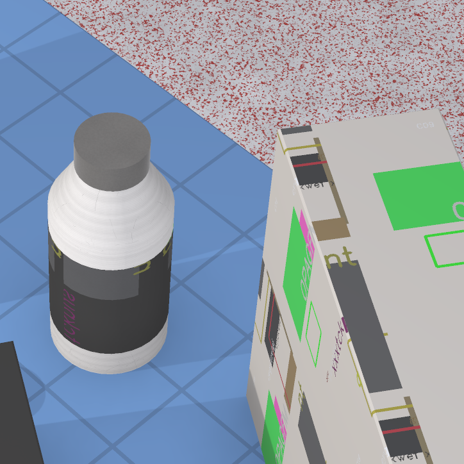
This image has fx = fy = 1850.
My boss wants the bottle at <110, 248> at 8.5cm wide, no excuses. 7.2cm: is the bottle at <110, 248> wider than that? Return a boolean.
False
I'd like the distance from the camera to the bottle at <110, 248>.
73cm.
